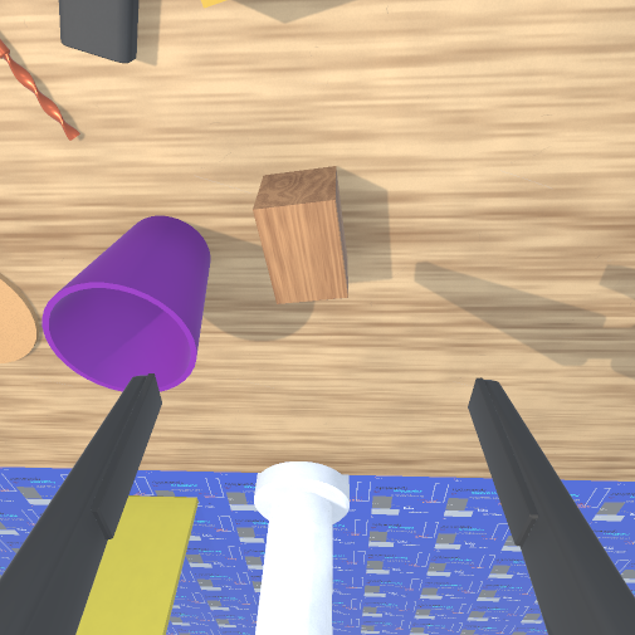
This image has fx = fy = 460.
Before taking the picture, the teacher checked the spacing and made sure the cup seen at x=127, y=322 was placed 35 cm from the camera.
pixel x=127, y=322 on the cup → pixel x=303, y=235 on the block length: 16 cm
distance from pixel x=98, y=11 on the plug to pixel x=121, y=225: 15 cm
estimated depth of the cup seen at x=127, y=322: 35 cm
